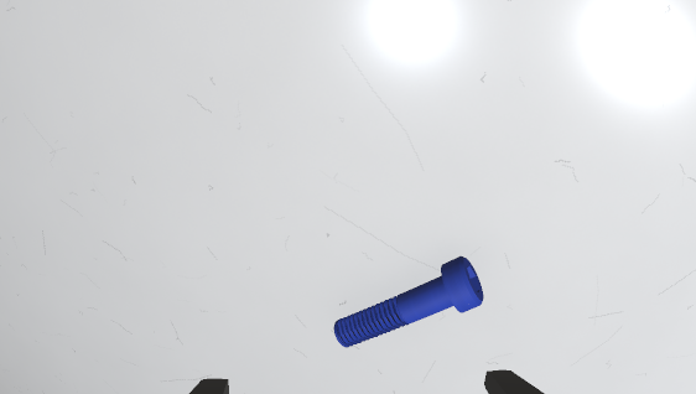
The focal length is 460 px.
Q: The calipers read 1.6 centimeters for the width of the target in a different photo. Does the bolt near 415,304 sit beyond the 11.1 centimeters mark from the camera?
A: yes
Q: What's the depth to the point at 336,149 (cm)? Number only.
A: 14.7
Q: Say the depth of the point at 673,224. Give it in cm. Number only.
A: 14.1
